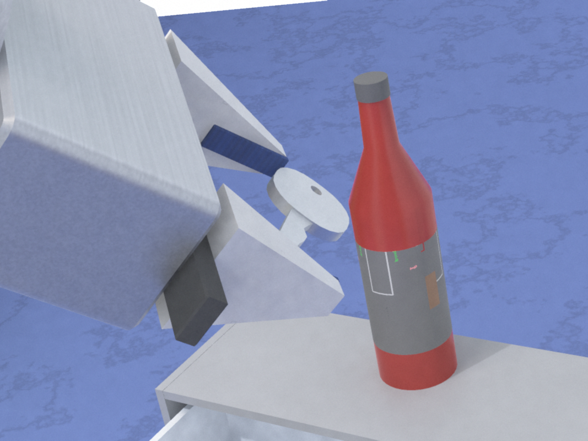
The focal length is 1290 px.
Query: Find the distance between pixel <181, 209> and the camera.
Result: 283 mm
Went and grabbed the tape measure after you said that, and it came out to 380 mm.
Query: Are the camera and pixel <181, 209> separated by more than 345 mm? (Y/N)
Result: Y
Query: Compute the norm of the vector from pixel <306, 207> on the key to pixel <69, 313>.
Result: 3158 mm
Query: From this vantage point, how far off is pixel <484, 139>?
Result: 4101 mm
